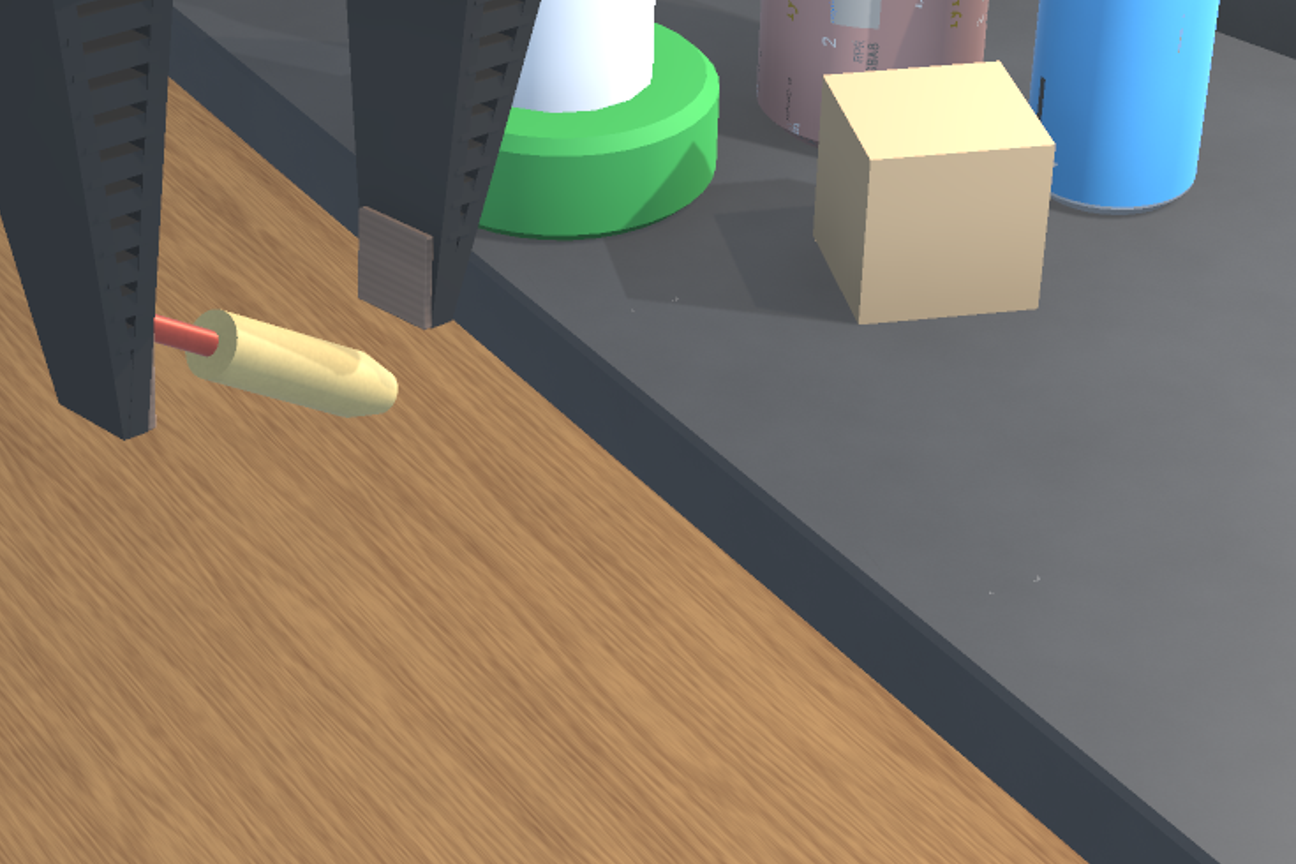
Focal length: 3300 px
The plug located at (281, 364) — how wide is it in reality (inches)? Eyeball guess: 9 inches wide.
0.4
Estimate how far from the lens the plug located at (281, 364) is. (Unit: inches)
19.3
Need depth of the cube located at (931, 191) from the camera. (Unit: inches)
37.1
